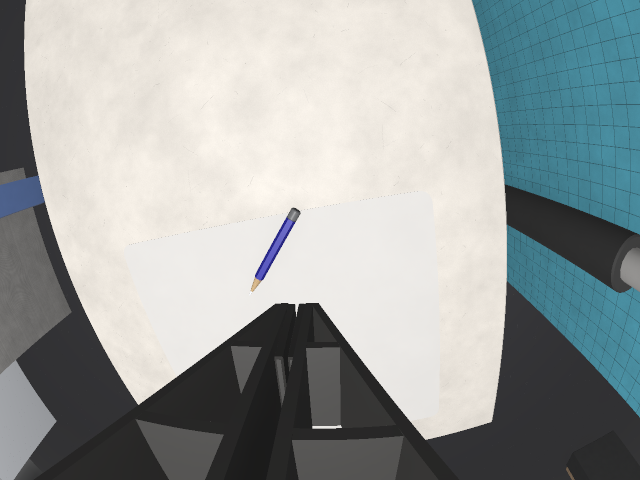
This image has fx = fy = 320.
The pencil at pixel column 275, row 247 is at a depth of 32cm.
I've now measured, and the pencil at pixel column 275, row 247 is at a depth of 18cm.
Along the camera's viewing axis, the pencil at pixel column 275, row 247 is 18cm out.
